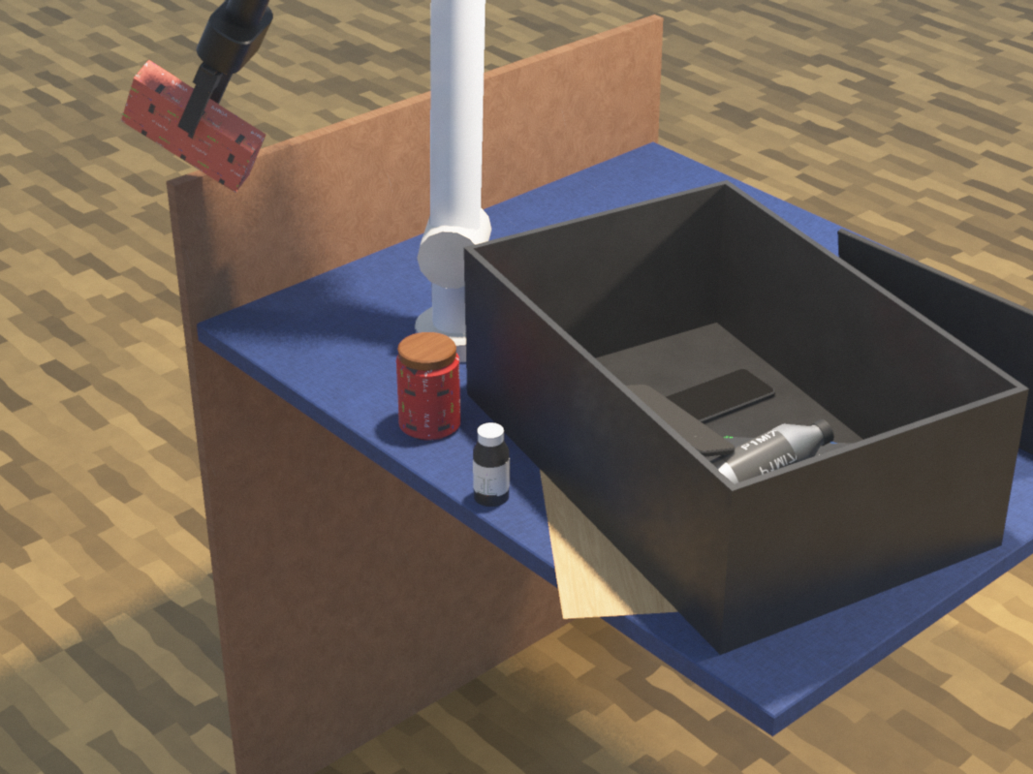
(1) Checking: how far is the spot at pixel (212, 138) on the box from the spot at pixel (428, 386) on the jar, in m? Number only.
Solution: 0.44
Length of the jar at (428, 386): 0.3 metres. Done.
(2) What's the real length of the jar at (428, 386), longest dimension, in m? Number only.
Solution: 0.3
